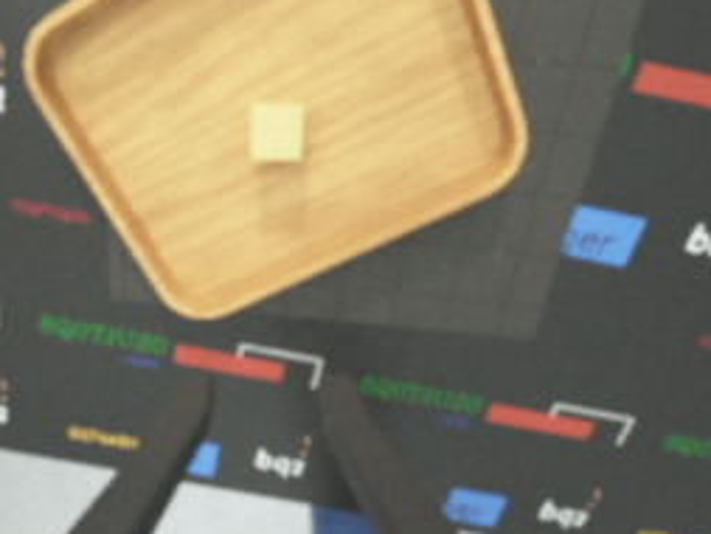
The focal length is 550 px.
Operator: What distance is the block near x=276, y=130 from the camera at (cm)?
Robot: 31.2
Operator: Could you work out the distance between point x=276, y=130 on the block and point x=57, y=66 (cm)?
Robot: 13.9
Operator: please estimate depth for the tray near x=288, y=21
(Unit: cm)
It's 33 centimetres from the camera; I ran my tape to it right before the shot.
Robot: 33
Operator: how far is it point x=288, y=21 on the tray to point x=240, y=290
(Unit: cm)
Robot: 17.1
